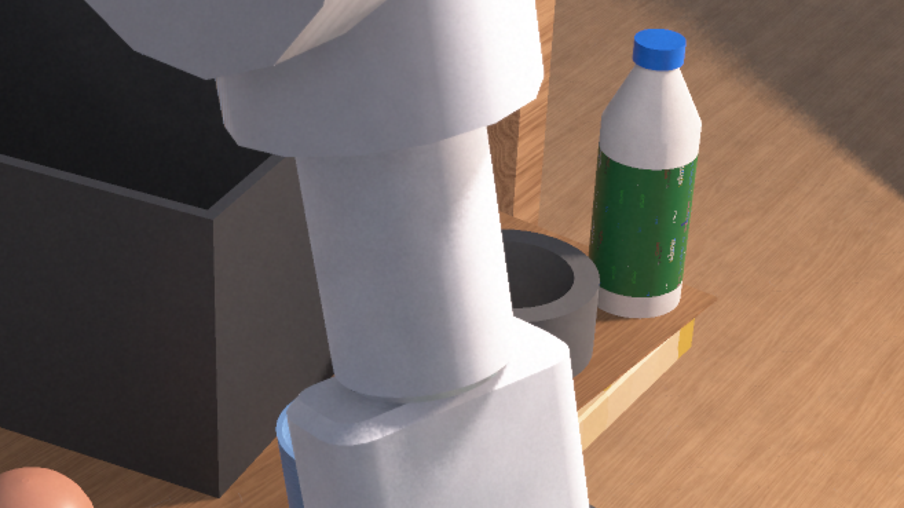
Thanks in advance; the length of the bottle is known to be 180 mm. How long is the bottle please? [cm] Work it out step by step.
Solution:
Physical size ≈ 18.0 cm (as stated)
No estimate is needed, so the answer is 18.0 cm.
